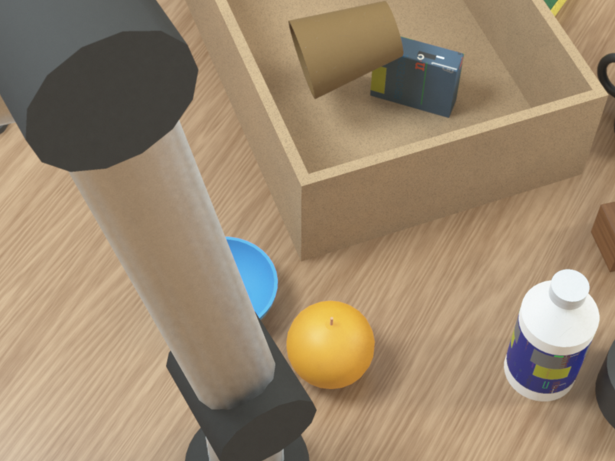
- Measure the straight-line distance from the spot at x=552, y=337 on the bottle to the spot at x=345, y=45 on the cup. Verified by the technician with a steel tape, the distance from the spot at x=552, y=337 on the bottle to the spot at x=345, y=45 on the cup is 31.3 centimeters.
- 31.3 centimeters
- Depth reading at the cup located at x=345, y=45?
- 101.1 centimeters
